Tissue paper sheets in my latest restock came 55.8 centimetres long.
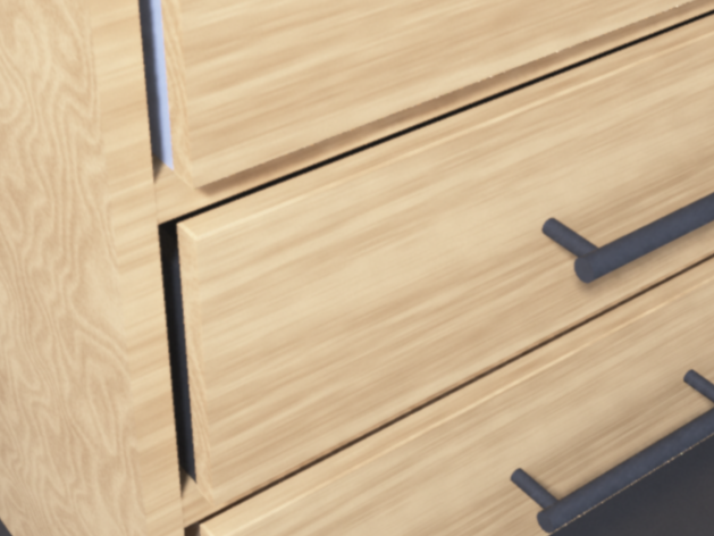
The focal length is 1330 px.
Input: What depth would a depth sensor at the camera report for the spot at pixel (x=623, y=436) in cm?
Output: 68.1 centimetres
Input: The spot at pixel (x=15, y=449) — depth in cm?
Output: 62.6 centimetres
